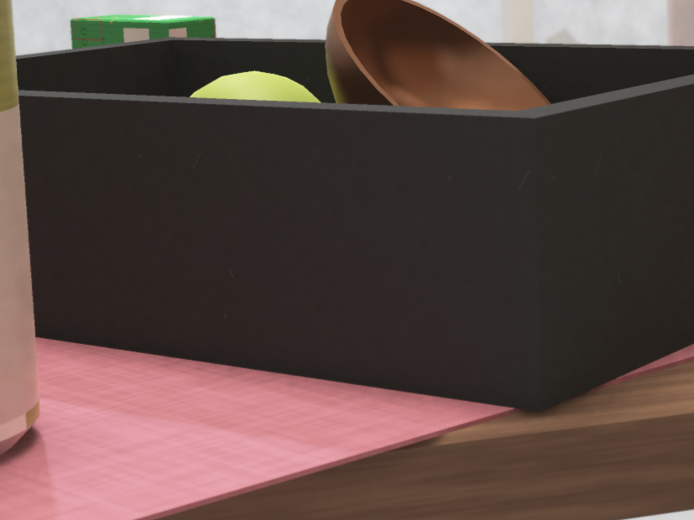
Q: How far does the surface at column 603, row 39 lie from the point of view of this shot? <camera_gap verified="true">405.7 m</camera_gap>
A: About 405.7 cm, going by the photo. Is 405.7 m a typo?
